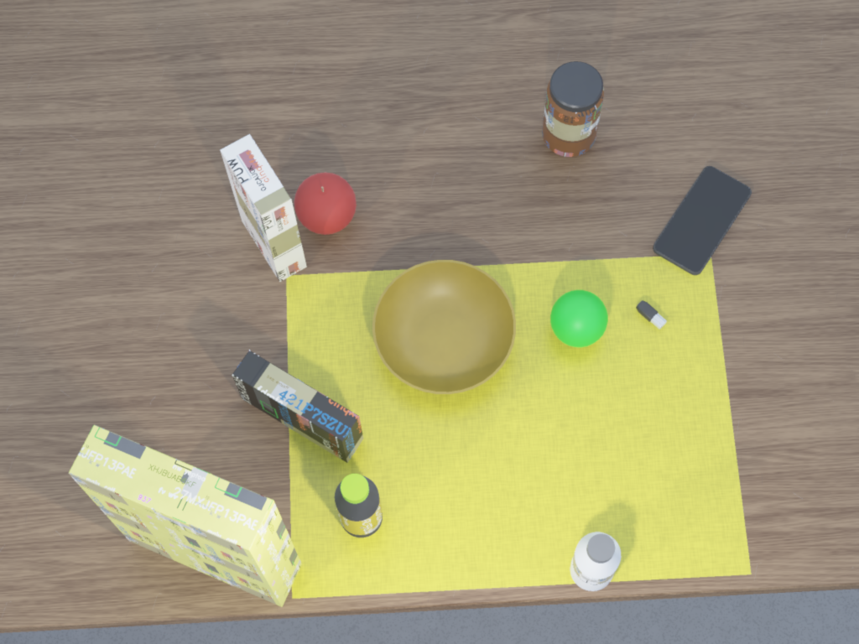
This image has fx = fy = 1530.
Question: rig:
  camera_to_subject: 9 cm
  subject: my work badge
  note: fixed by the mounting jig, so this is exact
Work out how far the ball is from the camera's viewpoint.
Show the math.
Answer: Actual span: about 6.7 cm
Opposite edges: (550, 318), (607, 318)
Span in the image = 607 - 550 = 57 px
Distance from the camera = focal length * actual span / span in the image = 1530 * 6.7 / 57 = 179.8 cm
